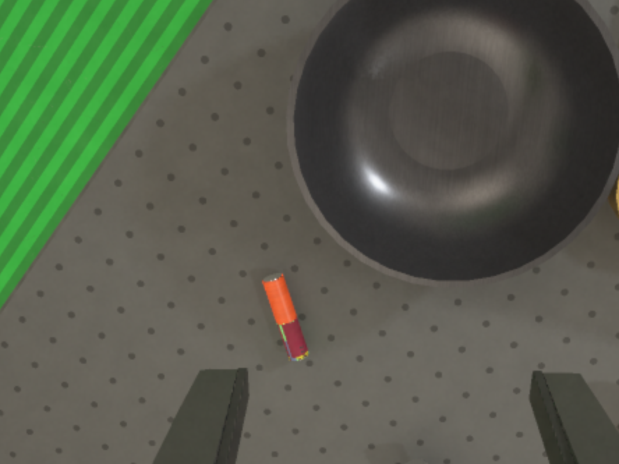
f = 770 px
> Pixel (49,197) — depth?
122.9 cm
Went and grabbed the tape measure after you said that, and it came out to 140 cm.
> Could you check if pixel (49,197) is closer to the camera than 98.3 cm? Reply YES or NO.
NO
